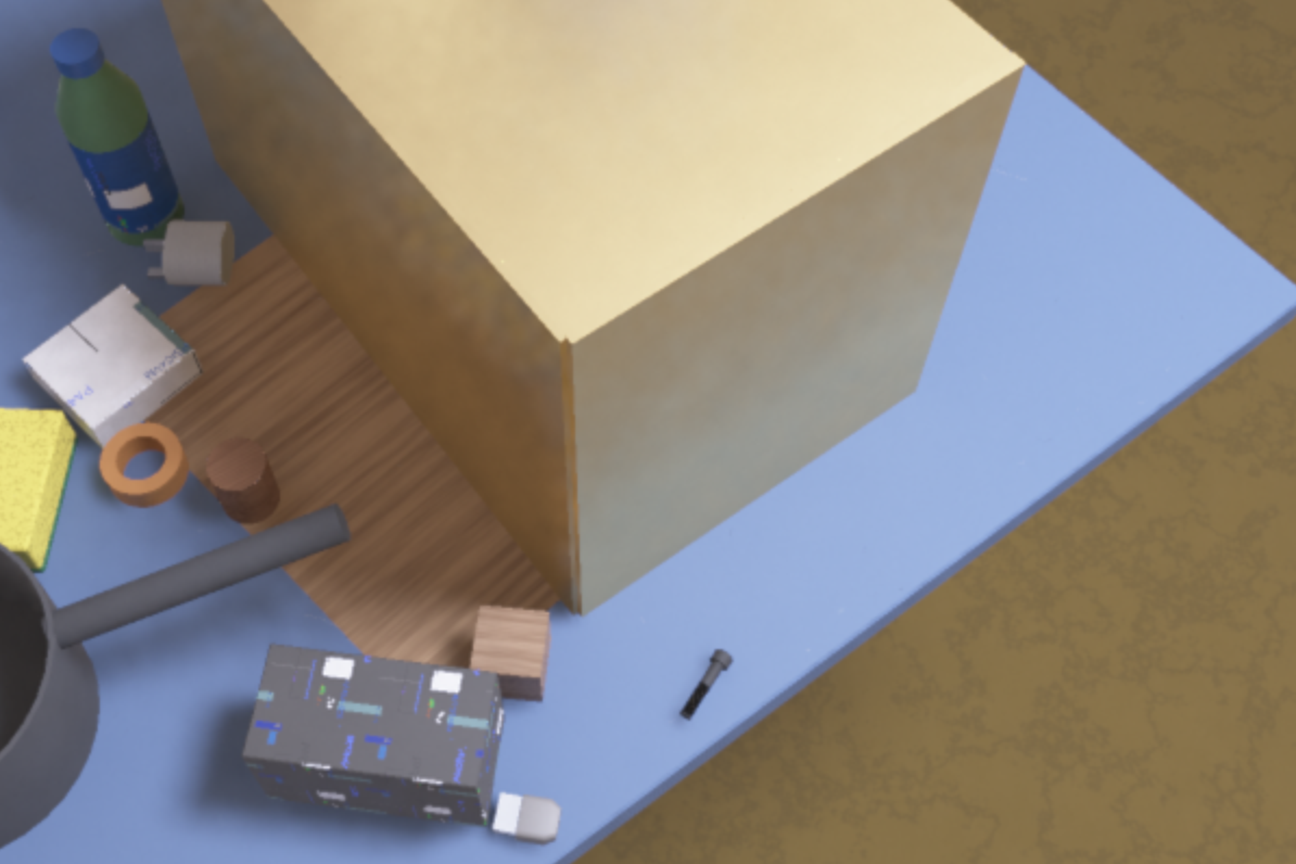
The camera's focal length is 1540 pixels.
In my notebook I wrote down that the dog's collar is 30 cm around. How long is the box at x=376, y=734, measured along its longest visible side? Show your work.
Distance ≈ 82.9 cm
Edges: (253, 717), (499, 751)
Apparent span = sqrt((499 - 253)^2 + (751 - 717)^2) = 248 px
Actual span = distance * apparent span / focal length = 82.9 * 248 / 1540 = 13.4 cm
